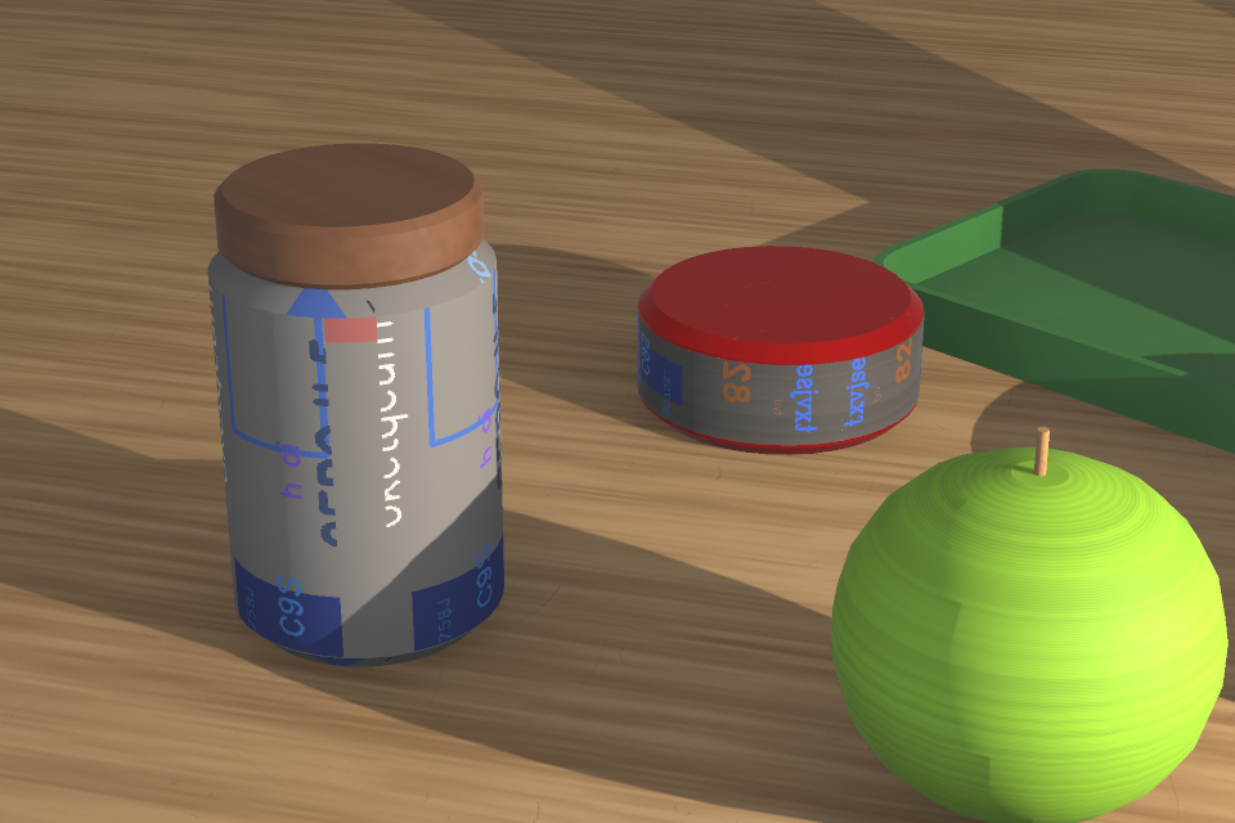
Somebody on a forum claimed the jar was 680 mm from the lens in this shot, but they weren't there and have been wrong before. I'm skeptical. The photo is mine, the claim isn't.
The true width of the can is 83 mm.
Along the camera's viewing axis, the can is 655 mm out.
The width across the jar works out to 66 mm.
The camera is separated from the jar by 528 mm.
